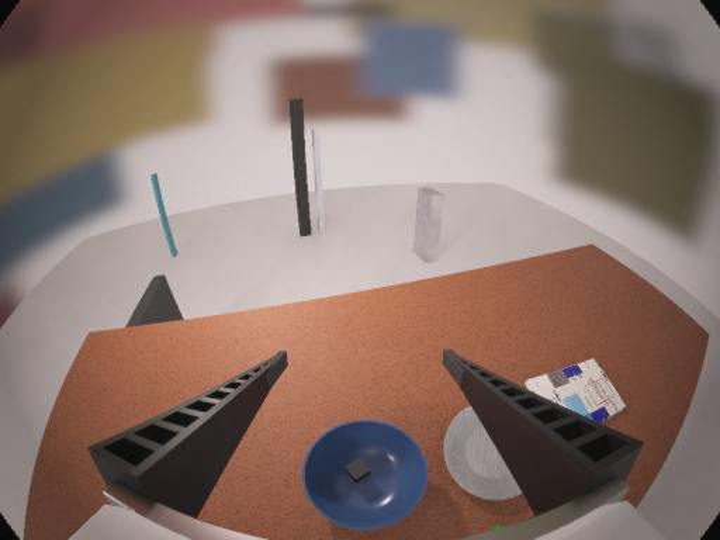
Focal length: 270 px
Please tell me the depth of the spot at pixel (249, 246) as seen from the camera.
264 cm.

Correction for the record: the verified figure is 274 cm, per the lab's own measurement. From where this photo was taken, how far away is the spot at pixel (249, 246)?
274 cm.

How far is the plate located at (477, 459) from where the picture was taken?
28 cm.

